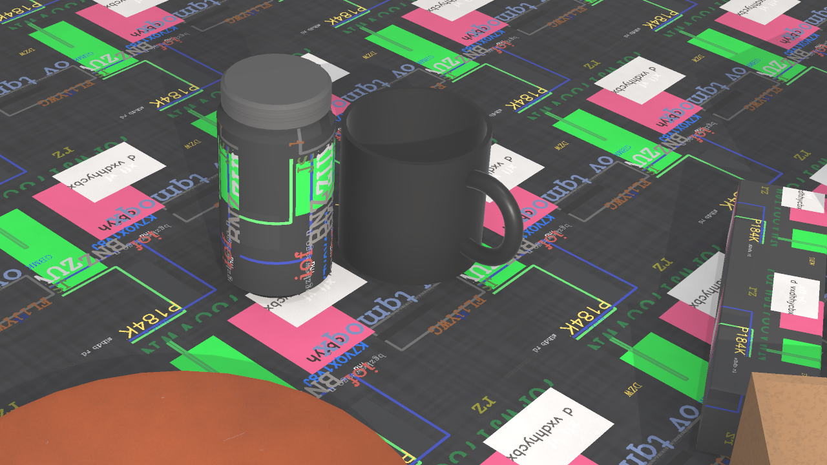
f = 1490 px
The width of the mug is 93 millimetres.
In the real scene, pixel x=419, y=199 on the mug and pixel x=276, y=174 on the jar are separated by 81 millimetres, point to point.
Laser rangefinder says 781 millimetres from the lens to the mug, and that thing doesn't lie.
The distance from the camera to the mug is 781 millimetres.
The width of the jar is 59 millimetres.
